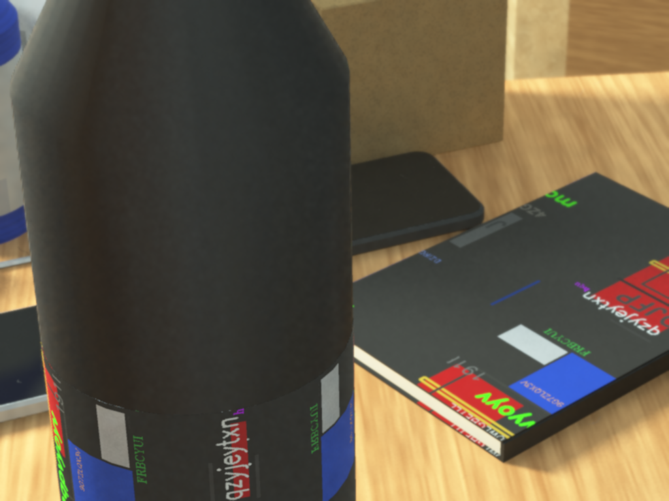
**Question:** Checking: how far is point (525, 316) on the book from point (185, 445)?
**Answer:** 32 cm

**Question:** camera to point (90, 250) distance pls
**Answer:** 44.1 cm

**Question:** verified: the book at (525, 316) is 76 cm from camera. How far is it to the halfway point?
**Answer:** 38 cm

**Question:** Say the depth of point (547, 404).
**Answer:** 70.5 cm

